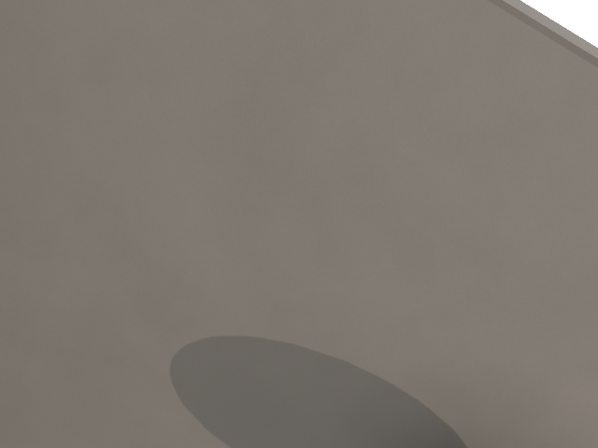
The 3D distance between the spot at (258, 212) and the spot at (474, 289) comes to 8 cm.
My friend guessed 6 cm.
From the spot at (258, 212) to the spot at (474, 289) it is 8 cm.
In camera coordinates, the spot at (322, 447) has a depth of 31 cm.
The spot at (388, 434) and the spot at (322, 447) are 3 cm apart.
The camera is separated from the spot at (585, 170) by 23 cm.
